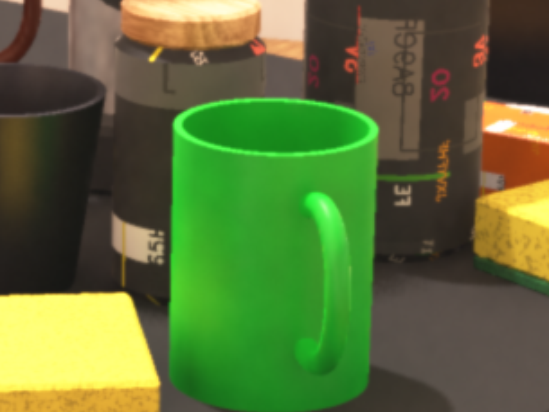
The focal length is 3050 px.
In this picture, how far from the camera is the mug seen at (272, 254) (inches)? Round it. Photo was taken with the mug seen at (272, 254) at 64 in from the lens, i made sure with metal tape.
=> 64 in
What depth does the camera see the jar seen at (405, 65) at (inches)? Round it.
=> Approximately 73 in
